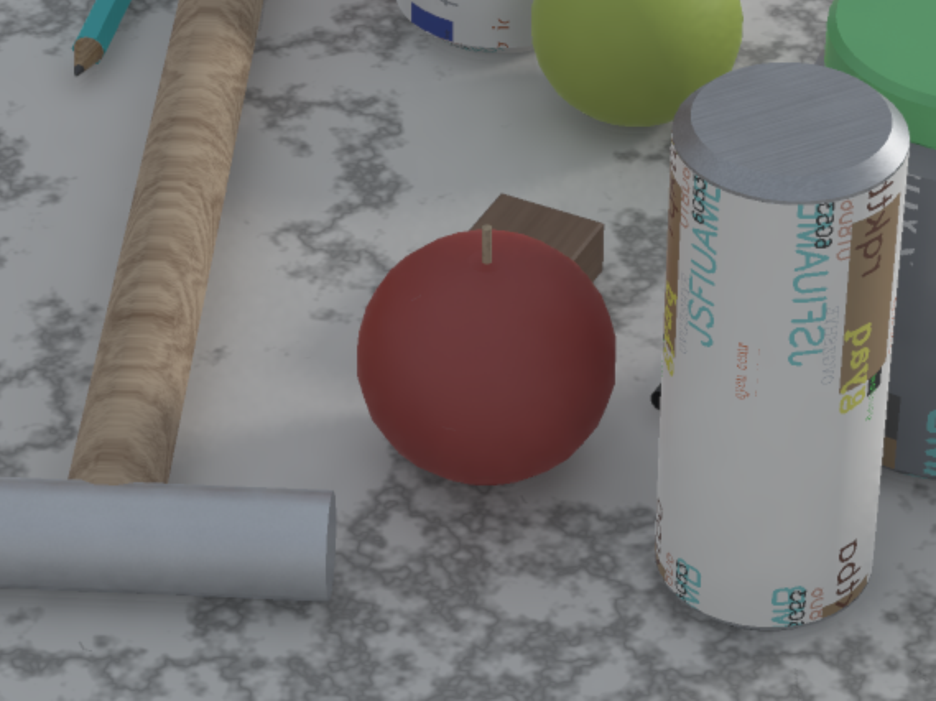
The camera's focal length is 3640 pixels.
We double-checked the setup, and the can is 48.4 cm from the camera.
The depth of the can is 48.4 cm.
